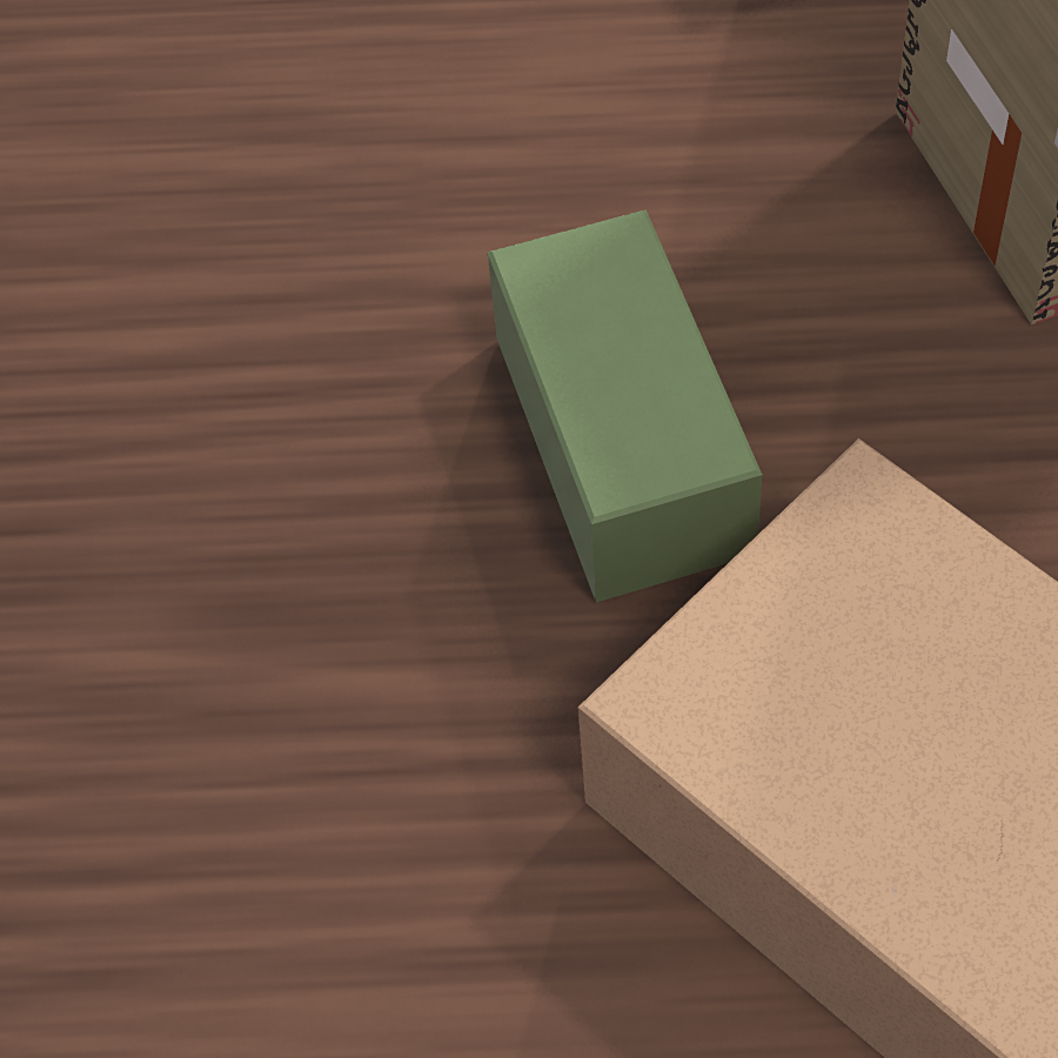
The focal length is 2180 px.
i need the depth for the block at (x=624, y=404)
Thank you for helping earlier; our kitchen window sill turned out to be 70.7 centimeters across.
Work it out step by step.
Actual size ≈ 7.8 cm
Edges: (563, 232), (692, 573)
Size in the image = √((692 - 563)² + (573 - 232)²) = 365 px
Depth = focal length · actual size / size in the image = 2180 · 7.8 / 365 = 46.6 cm
